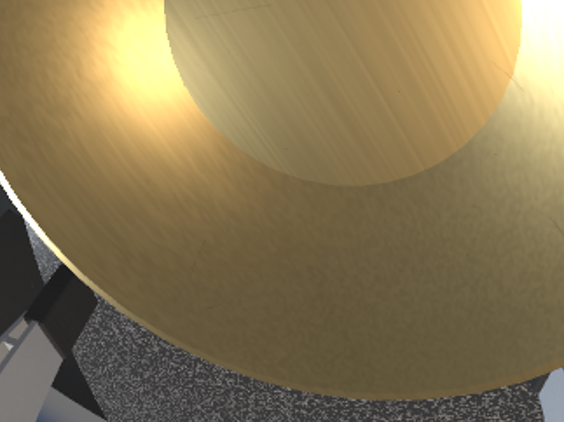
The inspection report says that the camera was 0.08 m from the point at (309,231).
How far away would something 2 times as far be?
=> 0.16 m.
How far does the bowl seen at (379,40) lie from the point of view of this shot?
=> 0.058 m.
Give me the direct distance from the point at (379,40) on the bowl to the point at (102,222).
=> 0.059 m.
